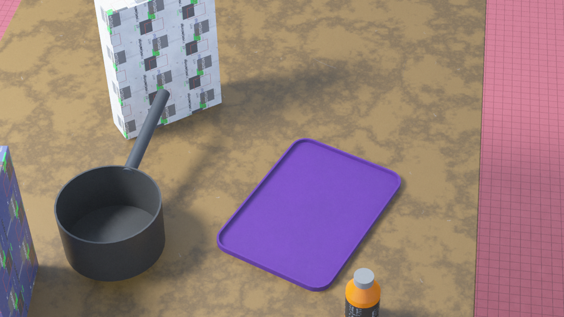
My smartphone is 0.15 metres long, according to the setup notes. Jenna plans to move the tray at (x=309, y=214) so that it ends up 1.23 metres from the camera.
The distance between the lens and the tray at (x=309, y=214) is 1.91 metres.
